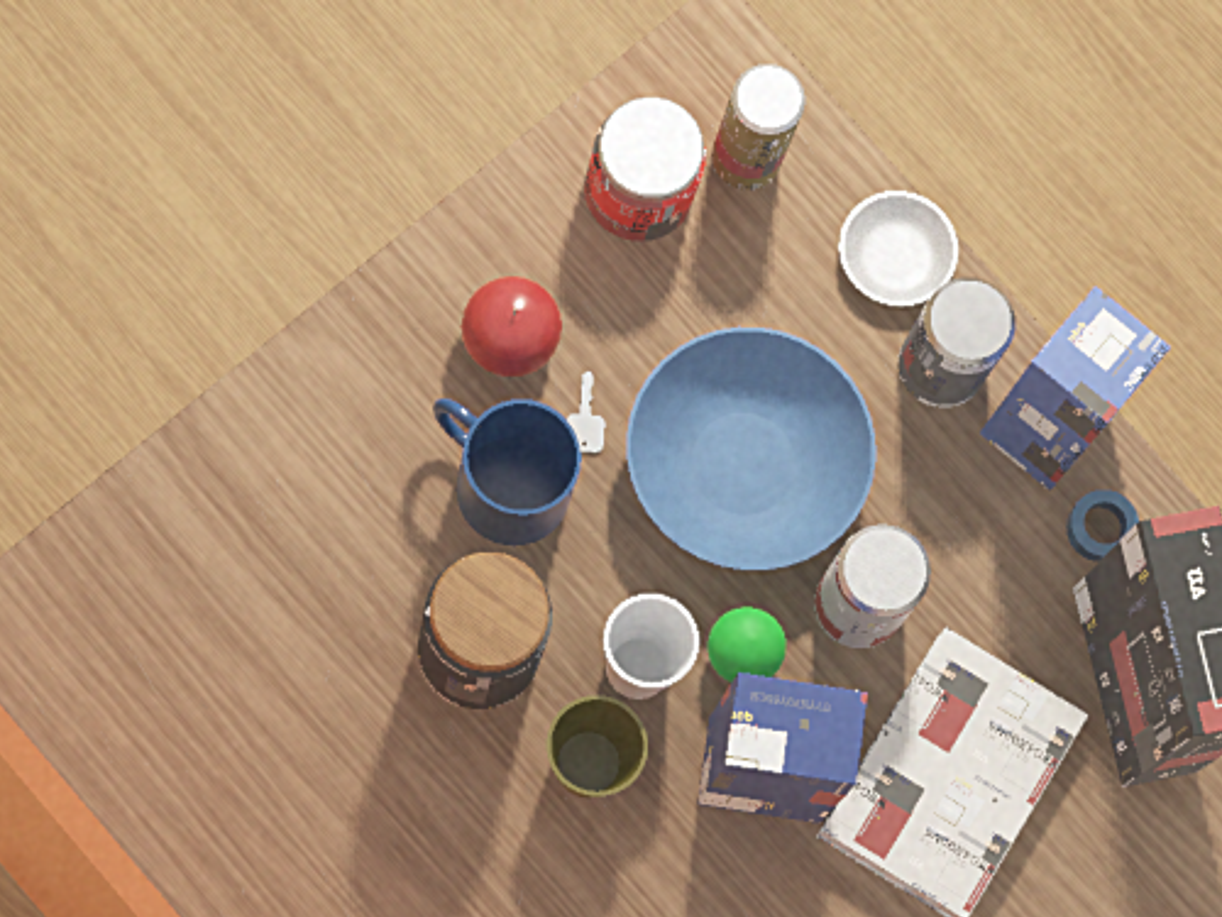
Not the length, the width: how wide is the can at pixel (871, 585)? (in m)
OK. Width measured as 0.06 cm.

Roughly 0.06 m. The 0.06 cm figure must have the wrong number or unit.

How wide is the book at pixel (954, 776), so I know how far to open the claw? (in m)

0.12 m.

